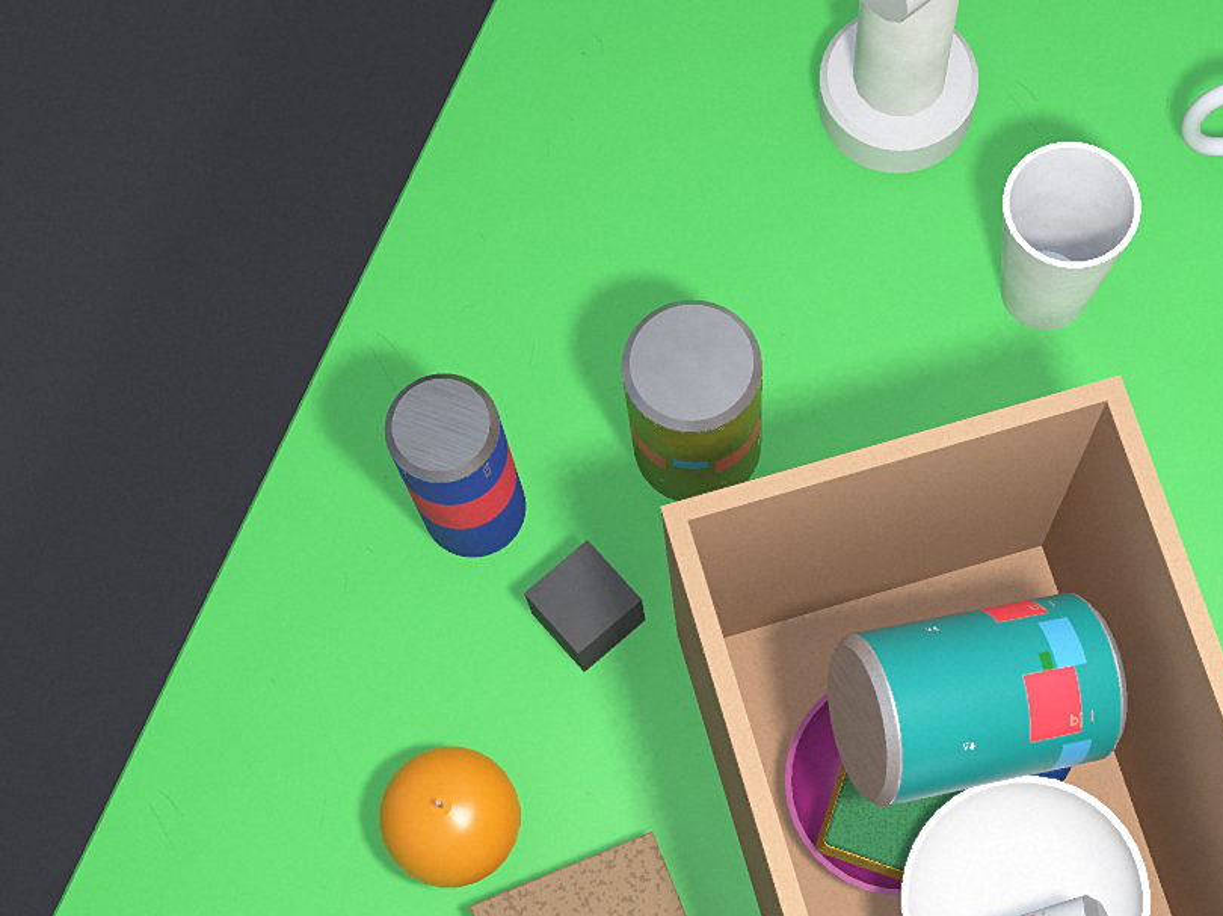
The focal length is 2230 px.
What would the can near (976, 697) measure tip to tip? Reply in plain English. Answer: The longest visible dimension of the can near (976, 697) is 126 millimetres.
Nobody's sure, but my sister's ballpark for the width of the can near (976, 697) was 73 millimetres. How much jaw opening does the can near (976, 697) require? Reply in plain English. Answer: The width across the can near (976, 697) works out to 72 millimetres.
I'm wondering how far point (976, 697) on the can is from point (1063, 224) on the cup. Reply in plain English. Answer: Between point (1063, 224) on the cup and point (976, 697) on the can, the distance is 337 millimetres.
